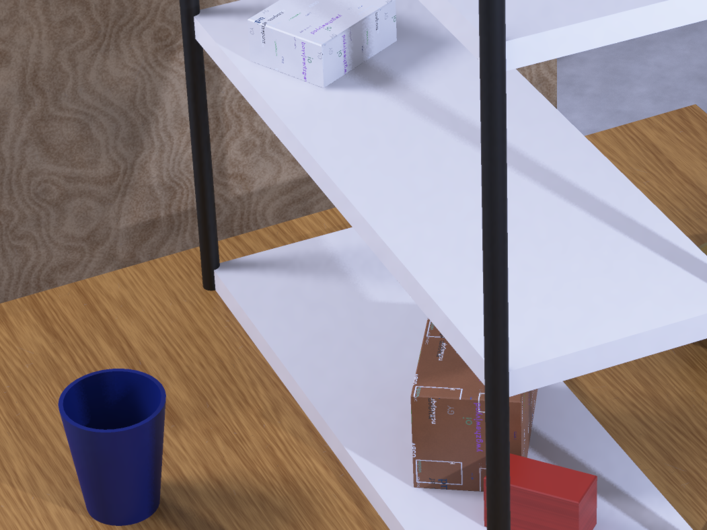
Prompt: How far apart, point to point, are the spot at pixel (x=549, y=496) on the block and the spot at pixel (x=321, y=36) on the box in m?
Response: 0.33 m

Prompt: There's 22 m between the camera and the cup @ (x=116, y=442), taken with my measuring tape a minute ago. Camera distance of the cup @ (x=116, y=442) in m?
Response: It looks closer to 1.76 m, so I'd double-check that 22 m.

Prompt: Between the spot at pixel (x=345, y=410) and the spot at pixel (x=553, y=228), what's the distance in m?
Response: 0.27 m

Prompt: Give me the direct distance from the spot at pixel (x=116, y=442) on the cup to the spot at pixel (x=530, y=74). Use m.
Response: 0.82 m

